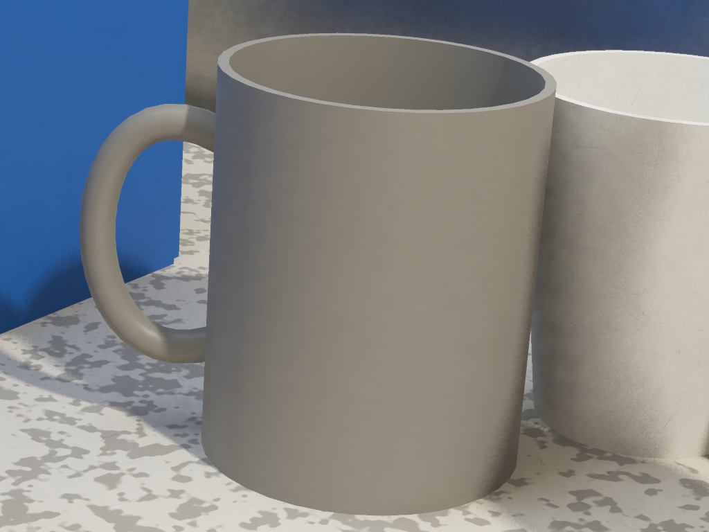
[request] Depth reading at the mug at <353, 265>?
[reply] 46.3 centimetres
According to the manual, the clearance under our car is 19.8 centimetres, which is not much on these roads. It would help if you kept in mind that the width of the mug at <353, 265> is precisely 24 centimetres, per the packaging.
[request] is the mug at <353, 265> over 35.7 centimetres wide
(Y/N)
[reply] N
